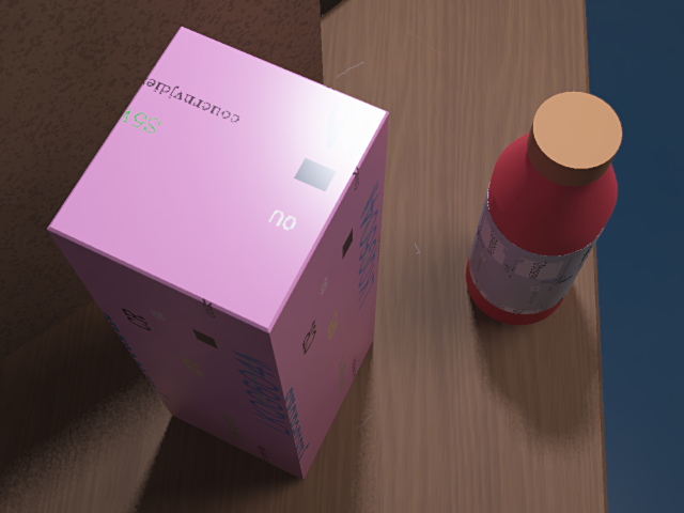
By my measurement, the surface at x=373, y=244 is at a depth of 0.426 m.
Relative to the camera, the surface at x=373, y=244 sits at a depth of 0.426 m.
